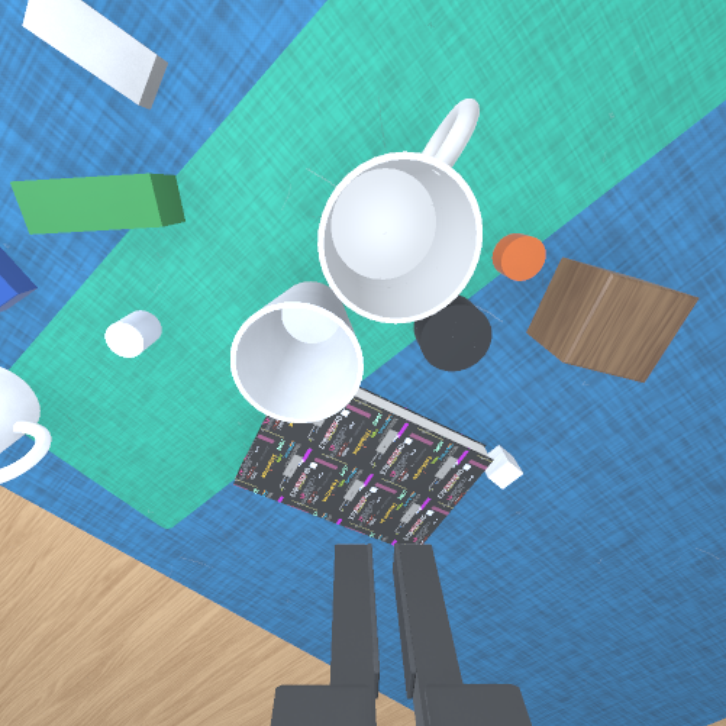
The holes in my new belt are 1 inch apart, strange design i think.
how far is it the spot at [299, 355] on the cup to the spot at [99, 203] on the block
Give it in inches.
6.2 inches
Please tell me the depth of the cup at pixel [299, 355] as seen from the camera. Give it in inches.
11.4 inches
